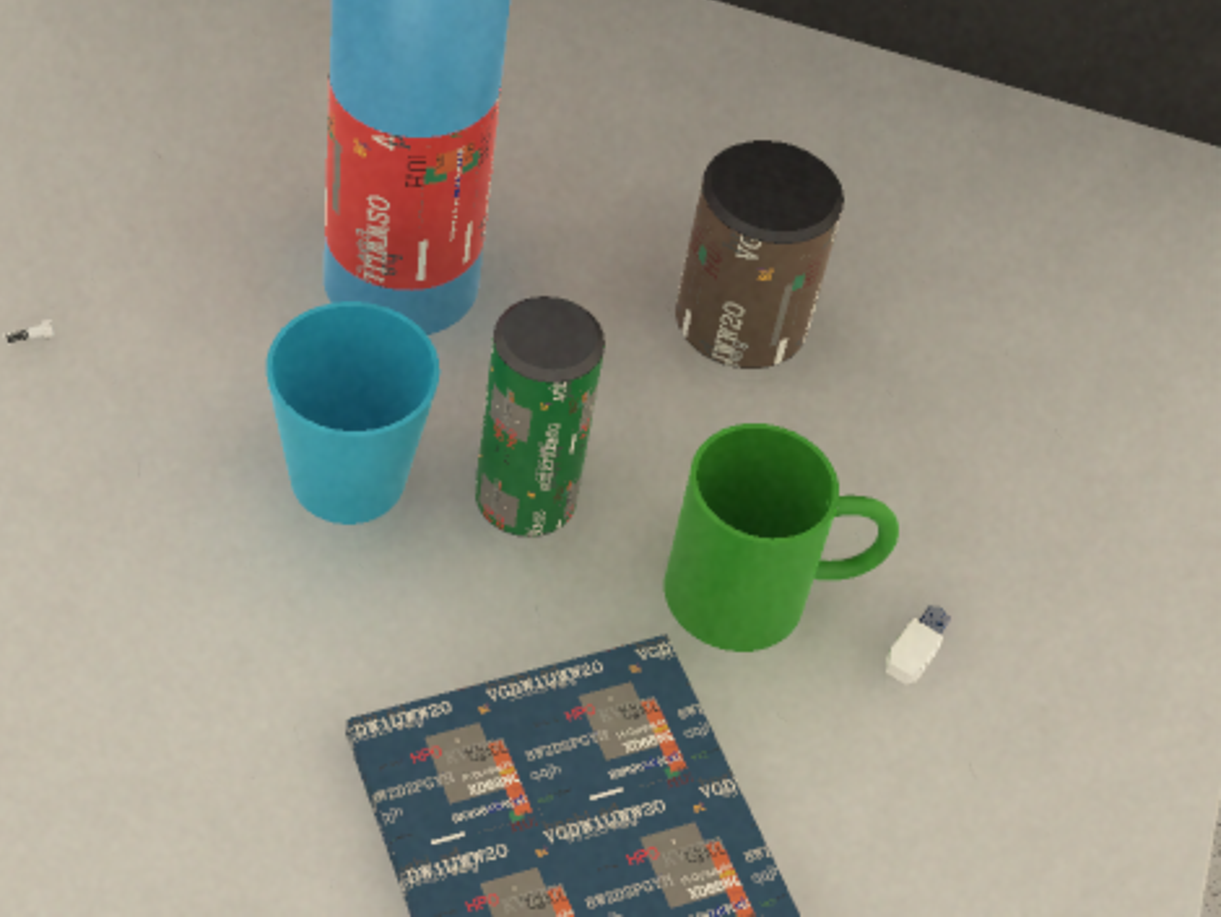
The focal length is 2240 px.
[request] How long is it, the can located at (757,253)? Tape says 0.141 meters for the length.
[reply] 0.141 meters.
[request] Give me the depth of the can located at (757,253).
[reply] 1.303 meters.
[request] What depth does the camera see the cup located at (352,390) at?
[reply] 1.313 meters.
